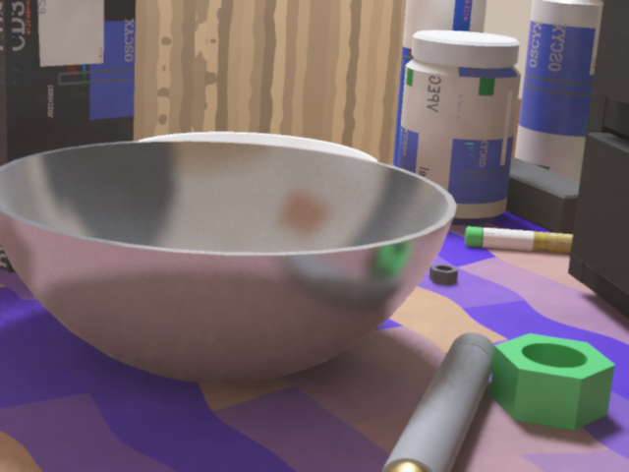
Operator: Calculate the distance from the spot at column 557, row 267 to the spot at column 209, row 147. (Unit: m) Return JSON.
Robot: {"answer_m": 0.203}
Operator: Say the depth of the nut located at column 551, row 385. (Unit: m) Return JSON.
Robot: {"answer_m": 0.395}
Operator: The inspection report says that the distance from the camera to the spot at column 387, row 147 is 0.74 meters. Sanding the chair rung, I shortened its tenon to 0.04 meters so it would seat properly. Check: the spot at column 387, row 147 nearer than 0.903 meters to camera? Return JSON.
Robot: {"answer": true}
